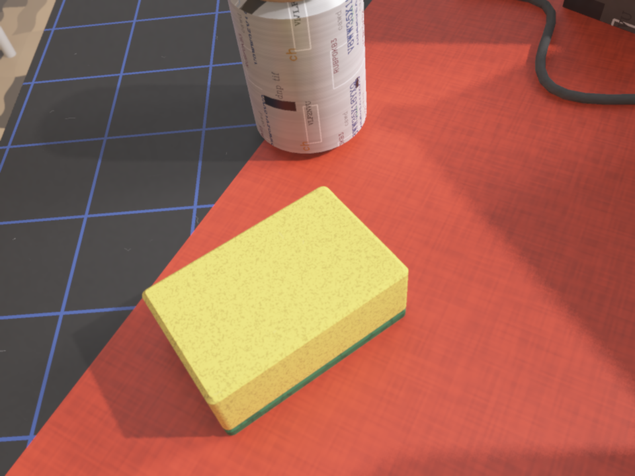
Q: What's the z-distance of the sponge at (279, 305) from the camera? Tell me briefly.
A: That's 23.5 centimetres.
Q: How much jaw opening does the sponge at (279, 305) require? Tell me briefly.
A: That'd be about 9.2 centimetres.
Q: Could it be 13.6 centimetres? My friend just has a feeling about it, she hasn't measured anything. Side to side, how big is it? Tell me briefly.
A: Maybe 9.2 centimetres.
